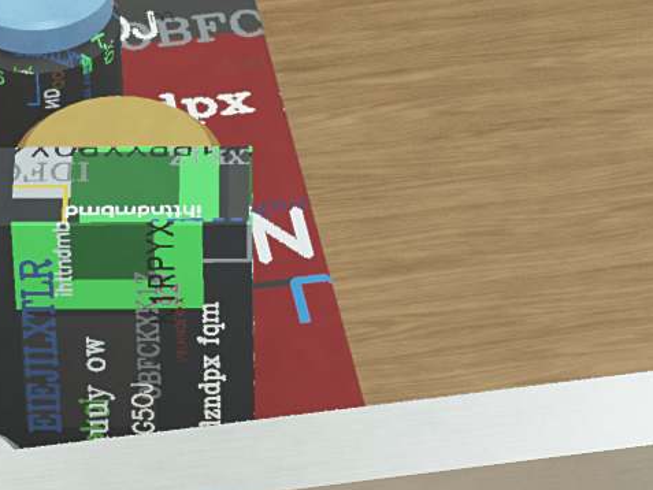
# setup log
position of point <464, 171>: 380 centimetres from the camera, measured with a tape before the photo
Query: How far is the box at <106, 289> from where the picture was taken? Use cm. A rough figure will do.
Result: approximately 176 centimetres
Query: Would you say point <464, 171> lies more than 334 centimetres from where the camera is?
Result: yes
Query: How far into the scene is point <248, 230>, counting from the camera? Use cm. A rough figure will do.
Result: approximately 174 centimetres
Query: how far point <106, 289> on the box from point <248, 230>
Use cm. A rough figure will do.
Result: approximately 7 centimetres
